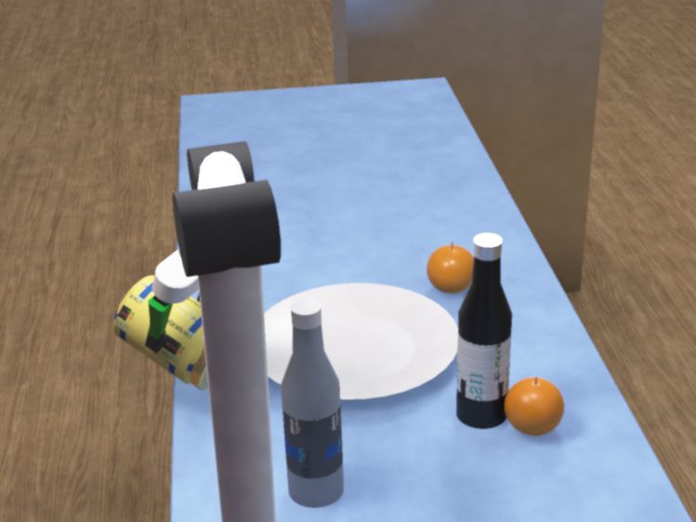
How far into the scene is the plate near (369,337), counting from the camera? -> approximately 1466 mm
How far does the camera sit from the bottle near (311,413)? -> approximately 1132 mm
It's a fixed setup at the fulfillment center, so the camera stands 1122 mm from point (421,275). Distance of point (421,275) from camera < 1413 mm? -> yes
